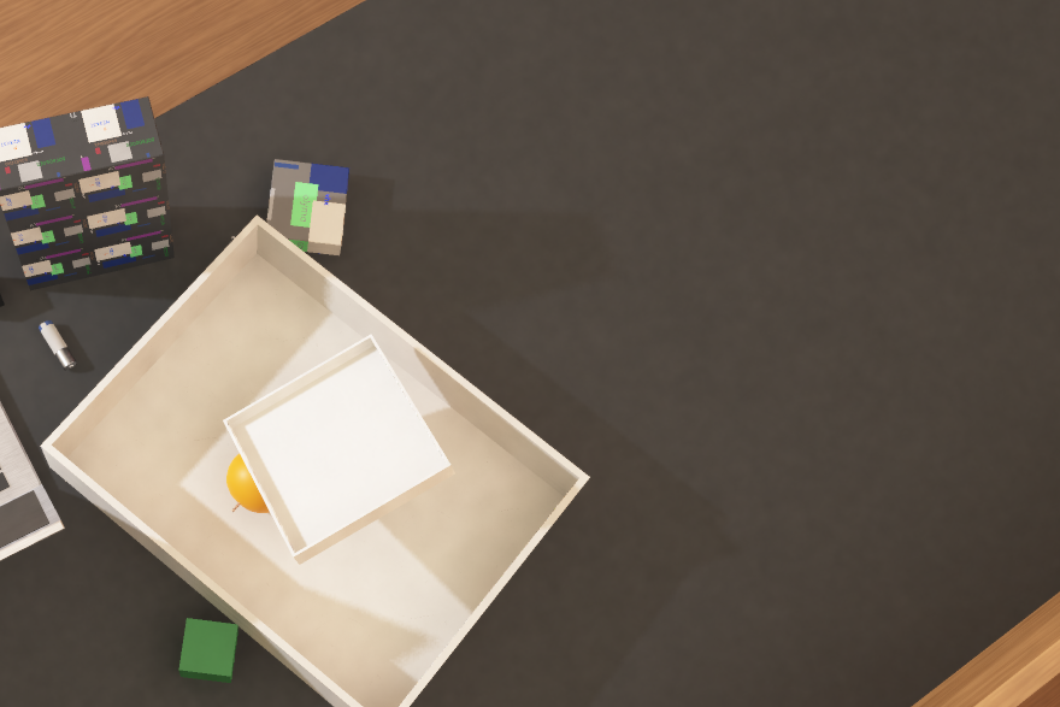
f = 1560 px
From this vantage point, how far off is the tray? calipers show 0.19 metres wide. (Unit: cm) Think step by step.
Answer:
Actual size = 19.0 cm (from the question)
Opposite edges: (260, 493), (413, 403)
Apparent size = √((413 - 260)² + (493 - 403)²) = 178 px
Distance from the camera = focal length × actual size / apparent size = 1560 × 19.0 / 178 = 166.5 cm
